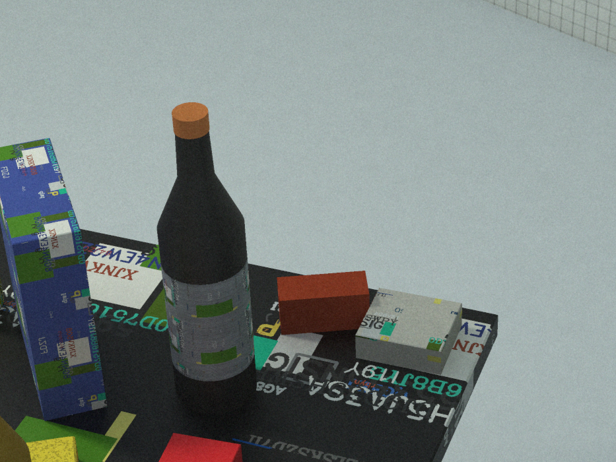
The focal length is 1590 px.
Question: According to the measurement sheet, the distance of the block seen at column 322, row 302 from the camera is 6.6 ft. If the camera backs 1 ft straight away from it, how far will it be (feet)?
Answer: 7.6 ft

